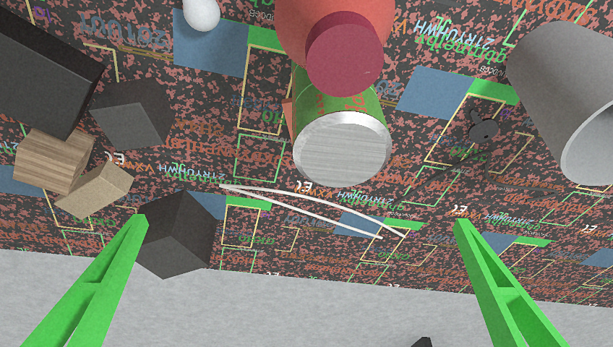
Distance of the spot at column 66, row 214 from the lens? 16.1 in
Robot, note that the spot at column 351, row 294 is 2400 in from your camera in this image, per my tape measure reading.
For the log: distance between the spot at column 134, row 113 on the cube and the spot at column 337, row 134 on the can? 7 in
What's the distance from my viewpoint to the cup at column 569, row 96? 8.5 in
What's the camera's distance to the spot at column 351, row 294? 2400 in can't be right. It looks like about 100.8 in.
